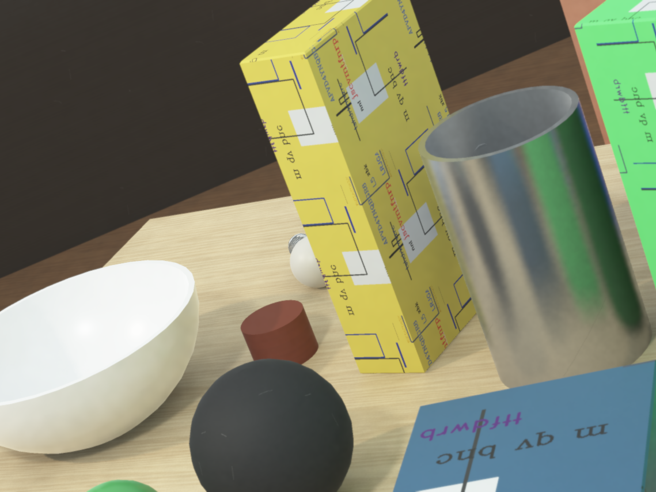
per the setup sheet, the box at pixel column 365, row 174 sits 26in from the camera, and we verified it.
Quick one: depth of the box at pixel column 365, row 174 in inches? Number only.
26

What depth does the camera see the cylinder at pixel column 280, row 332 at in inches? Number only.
28.4

